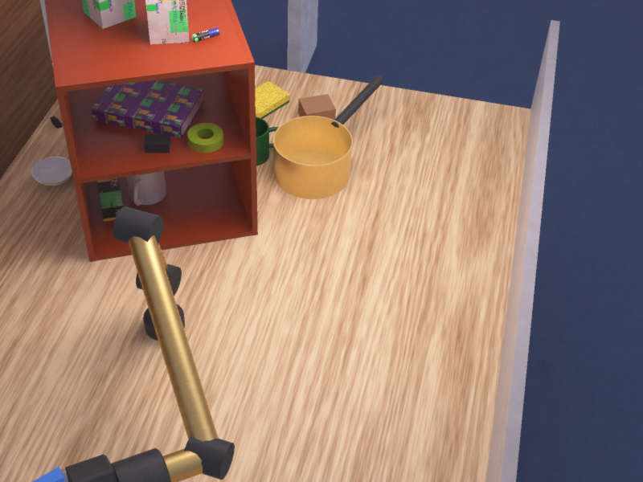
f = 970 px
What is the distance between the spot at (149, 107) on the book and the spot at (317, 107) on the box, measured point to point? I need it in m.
around 0.48m

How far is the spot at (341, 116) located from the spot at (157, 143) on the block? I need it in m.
around 0.47m

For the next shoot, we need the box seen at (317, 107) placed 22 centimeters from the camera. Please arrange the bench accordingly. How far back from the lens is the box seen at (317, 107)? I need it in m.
around 2.23m

